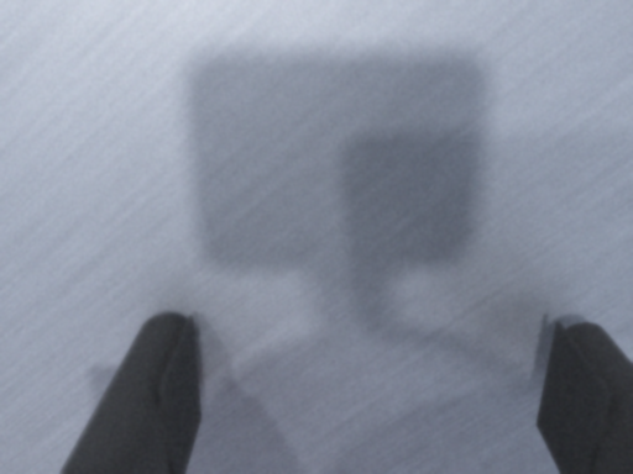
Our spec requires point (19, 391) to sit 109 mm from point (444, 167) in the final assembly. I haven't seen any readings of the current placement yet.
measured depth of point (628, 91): 96 mm
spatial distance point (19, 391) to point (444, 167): 95 mm
